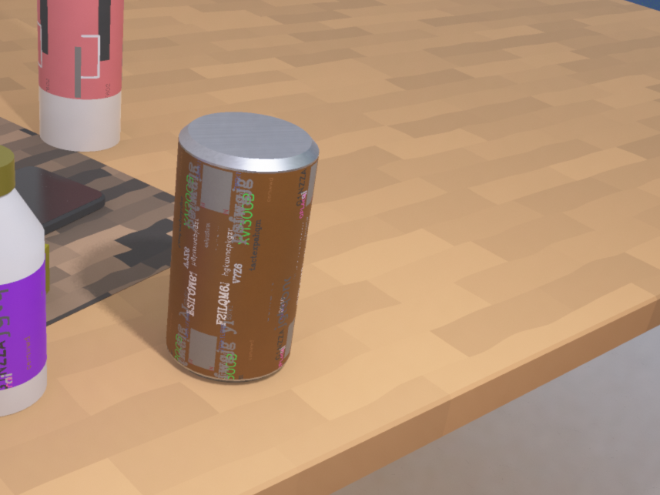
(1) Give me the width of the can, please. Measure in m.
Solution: 0.063 metres
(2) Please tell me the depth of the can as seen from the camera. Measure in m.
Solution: 0.436 metres
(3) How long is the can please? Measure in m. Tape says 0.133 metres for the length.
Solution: 0.133 metres
